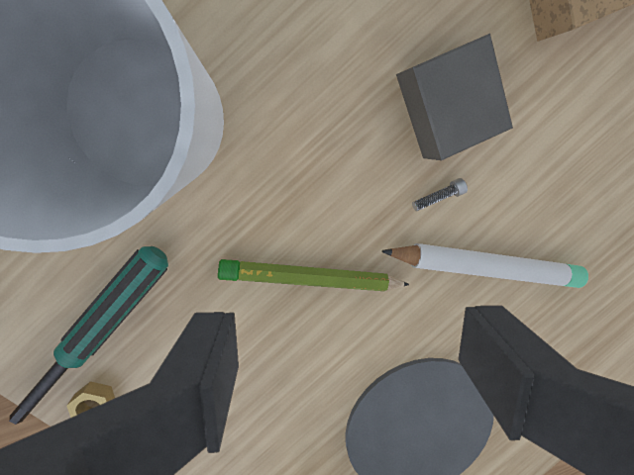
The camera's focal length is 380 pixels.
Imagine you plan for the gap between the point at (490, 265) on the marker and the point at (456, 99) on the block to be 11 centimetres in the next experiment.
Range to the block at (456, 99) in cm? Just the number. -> 18.2
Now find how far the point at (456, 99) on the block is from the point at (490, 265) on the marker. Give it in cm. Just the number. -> 9.6
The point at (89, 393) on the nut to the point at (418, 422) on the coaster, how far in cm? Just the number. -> 19.7
